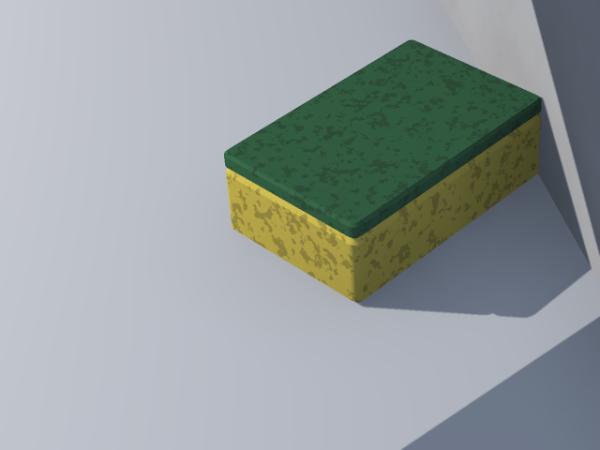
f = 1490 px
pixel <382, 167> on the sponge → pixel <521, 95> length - 6 cm
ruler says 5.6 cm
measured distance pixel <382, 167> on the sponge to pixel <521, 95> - 5.6 cm
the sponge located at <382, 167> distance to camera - 43.4 cm
